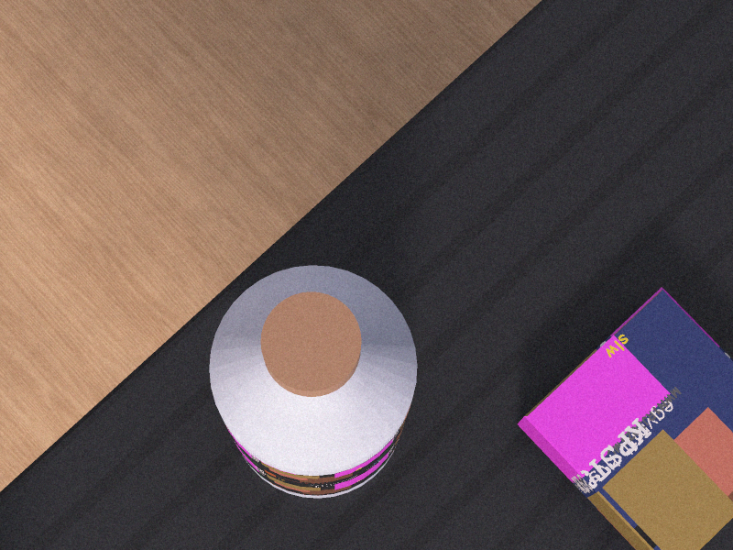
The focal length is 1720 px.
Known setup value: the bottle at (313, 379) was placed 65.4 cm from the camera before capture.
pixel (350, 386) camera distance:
68.3 cm
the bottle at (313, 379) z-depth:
65.4 cm
